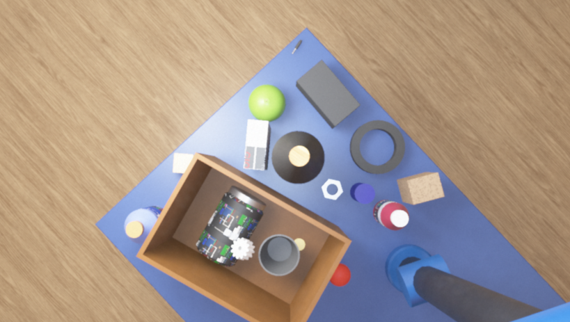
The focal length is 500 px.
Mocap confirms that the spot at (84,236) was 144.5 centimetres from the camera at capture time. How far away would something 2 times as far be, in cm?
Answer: It works out to 289 centimetres.
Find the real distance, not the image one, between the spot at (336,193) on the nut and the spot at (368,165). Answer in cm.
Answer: It comes to 7.7 centimetres.
